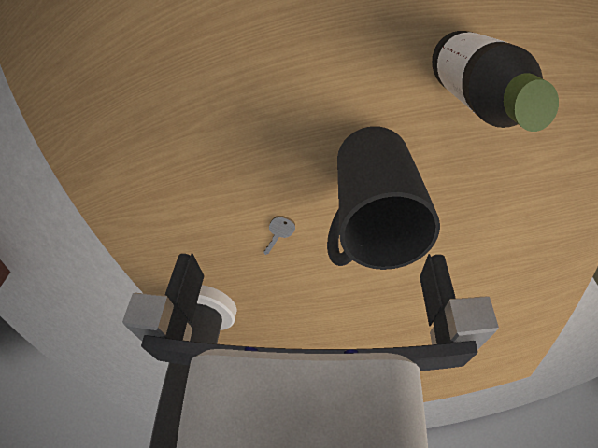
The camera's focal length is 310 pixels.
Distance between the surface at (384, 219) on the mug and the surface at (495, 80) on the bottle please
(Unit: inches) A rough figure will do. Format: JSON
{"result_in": 6}

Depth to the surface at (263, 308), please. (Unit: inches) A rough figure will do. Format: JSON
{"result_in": 17}

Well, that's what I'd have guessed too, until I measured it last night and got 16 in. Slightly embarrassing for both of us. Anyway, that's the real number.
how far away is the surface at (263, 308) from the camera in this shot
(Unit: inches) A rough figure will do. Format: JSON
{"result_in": 16}

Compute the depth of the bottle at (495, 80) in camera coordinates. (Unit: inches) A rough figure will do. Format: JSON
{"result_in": 5}

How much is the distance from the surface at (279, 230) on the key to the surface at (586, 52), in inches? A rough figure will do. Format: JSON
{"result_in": 14}

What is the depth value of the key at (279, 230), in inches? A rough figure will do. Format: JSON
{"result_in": 12}

